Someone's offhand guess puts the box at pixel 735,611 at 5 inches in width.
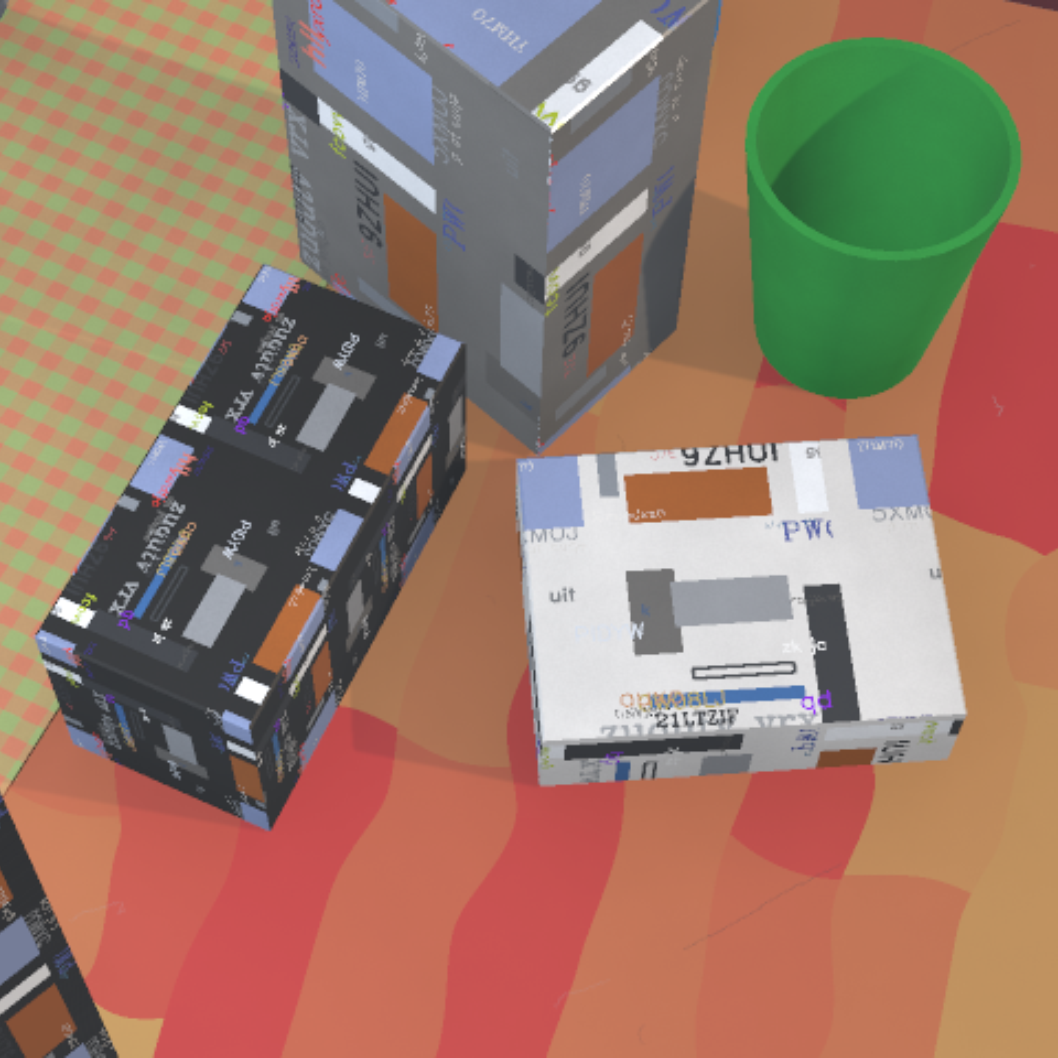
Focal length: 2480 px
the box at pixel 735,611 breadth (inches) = 4.6
